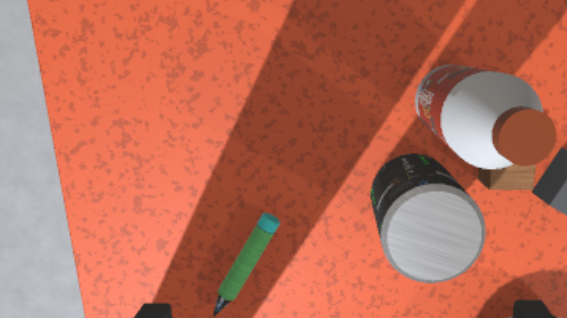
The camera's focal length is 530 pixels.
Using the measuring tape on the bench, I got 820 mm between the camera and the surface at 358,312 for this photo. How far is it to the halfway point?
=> That comes to 410 mm.
